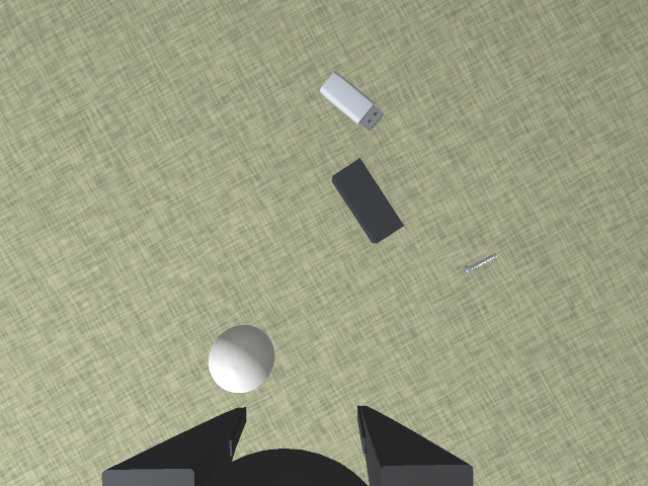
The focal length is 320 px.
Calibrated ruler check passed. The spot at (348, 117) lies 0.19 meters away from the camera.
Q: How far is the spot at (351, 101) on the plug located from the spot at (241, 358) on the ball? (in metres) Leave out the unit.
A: 0.15
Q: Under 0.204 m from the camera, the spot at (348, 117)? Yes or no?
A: Yes.
